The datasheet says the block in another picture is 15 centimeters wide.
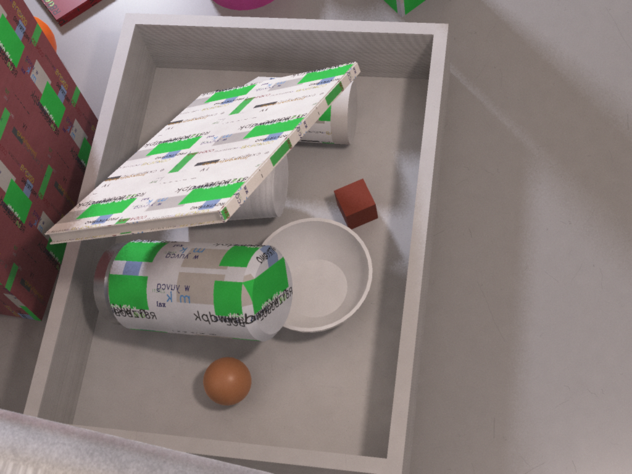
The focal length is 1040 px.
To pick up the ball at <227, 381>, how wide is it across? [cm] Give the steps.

Depth ~ 85.1 cm
Endpoints: (205, 373), (249, 389)
Apparent size = sqrt((249 - 205)**2 + (389 - 373)**2) = 47 px
True size = depth * apparent size / focal length = 85.1 * 47 / 1040 = 3.8 cm
